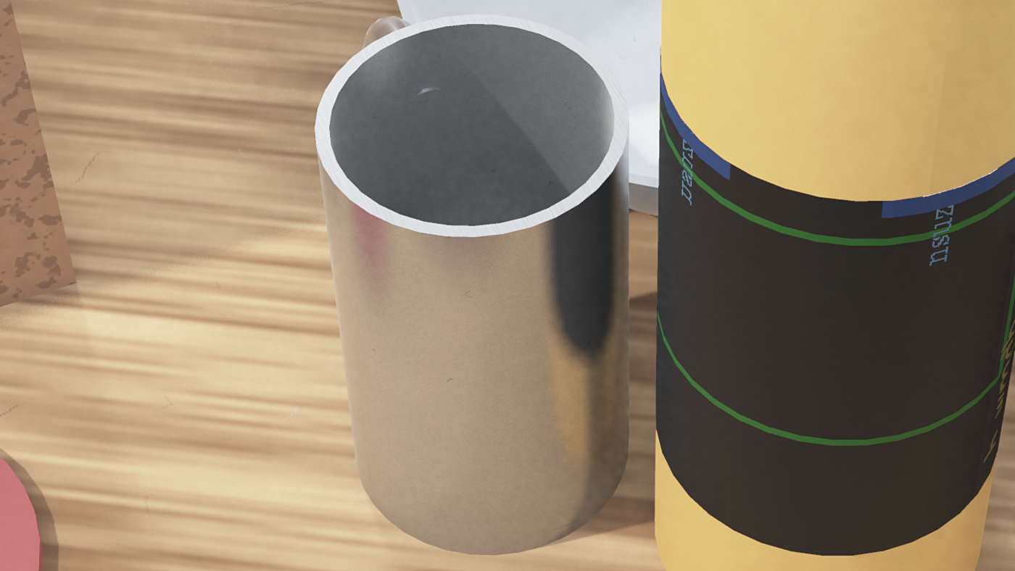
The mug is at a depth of 55 centimeters.
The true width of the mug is 6.4 centimeters.
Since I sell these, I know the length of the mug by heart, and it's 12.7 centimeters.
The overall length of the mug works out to 12.7 centimeters.
